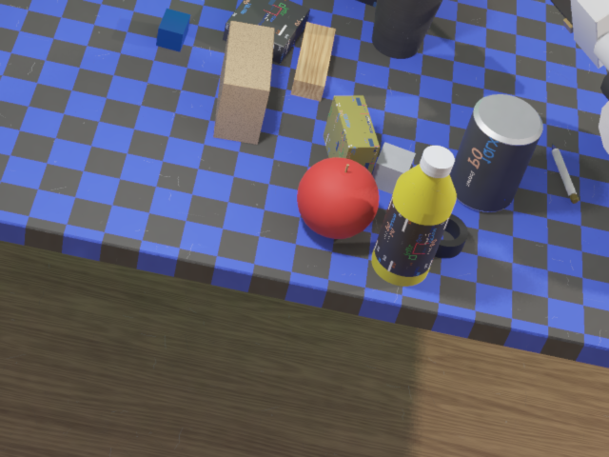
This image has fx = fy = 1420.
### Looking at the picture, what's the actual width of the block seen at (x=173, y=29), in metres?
approx. 0.03 metres

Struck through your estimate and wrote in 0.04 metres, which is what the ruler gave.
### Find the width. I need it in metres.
0.04 metres

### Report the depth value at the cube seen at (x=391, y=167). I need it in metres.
approx. 1.82 metres

